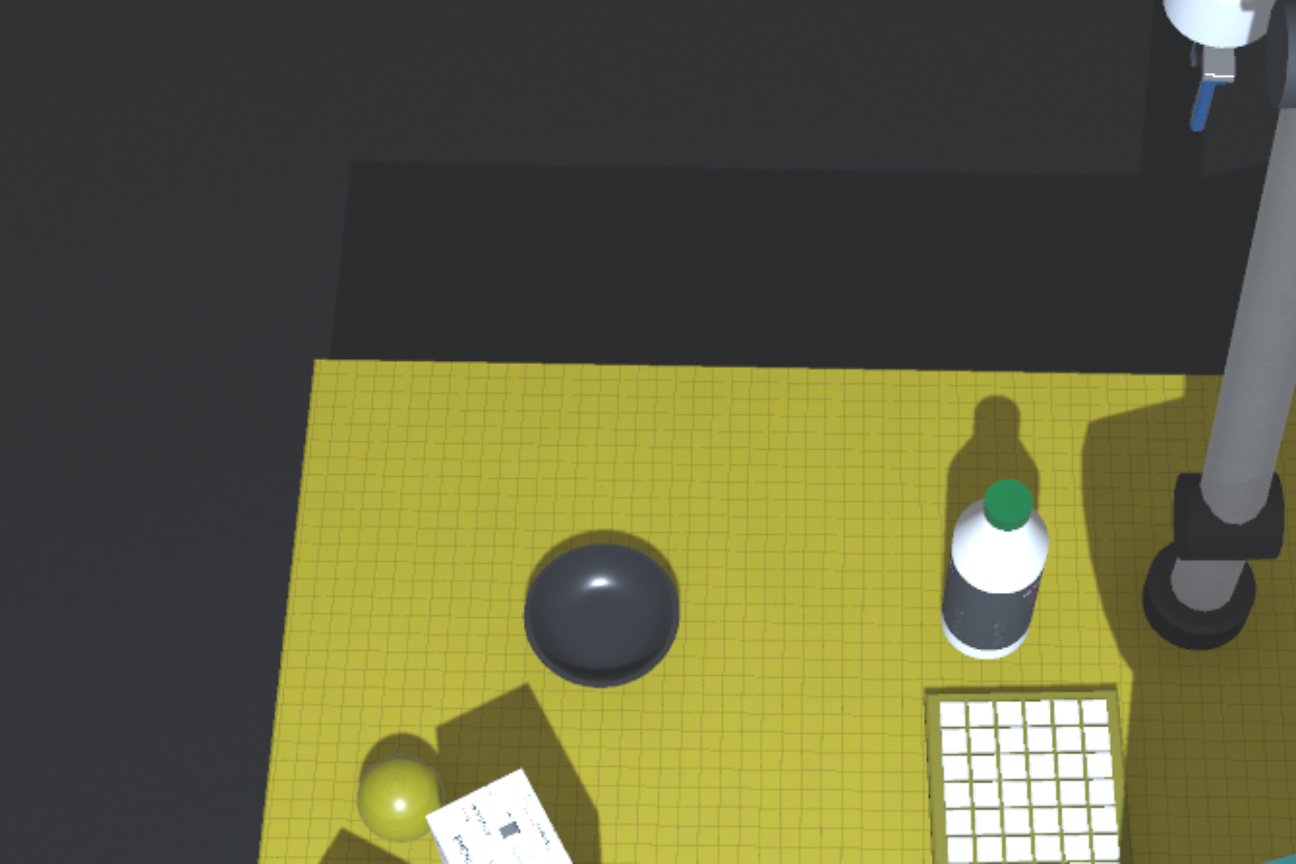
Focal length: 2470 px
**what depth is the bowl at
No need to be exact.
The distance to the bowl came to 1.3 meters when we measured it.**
1.3 meters

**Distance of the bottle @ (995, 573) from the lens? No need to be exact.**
Around 1.2 meters

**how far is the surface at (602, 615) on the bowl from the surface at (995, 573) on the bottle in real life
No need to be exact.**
Around 0.2 meters

